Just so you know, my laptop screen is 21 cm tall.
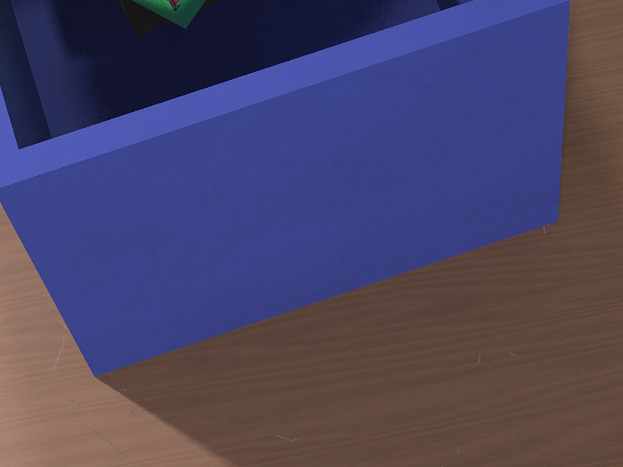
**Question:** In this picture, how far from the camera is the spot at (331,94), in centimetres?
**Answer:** 64.3 cm.

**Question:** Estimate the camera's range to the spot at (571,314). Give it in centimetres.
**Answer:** 77.3 cm.

